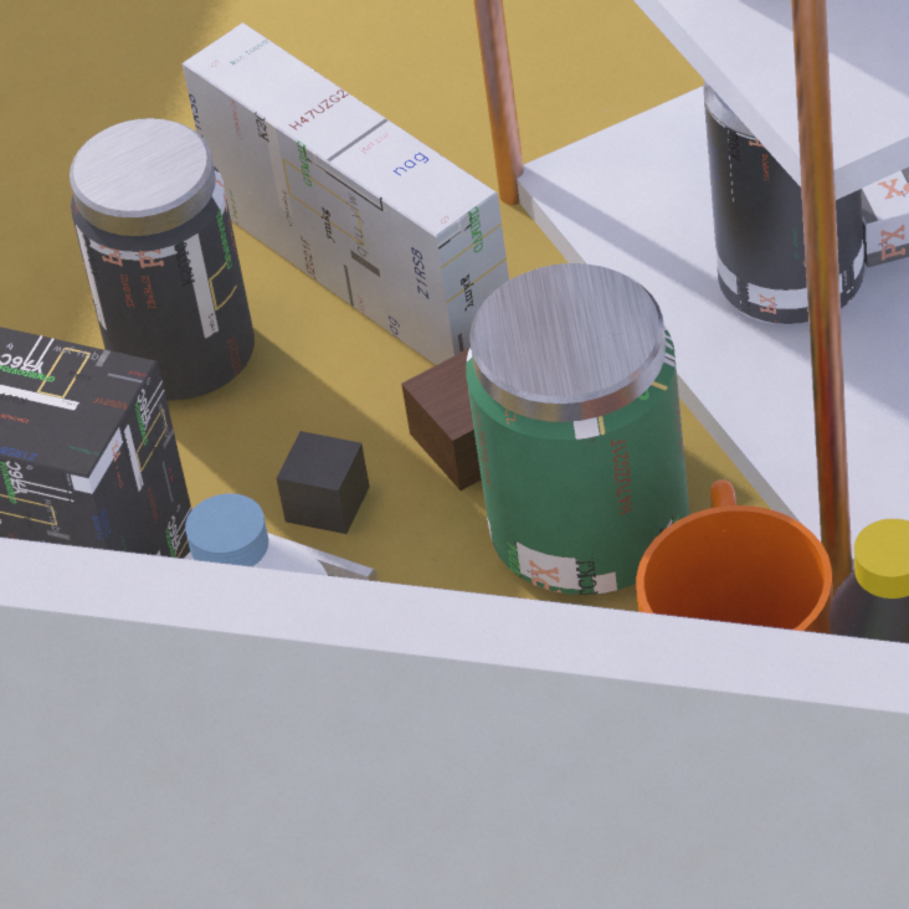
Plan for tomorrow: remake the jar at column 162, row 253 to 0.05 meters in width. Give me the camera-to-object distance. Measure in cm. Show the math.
Real size ≈ 6.5 cm
Edges: (87, 274), (235, 243)
Size in the image = √((235 − 87)² + (274 − 243)²) = 151 px
Focal length ≈ 4010 px
Depth = focal length × real size / size in the image = 4010 × 6.5 / 151 = 172.6 cm
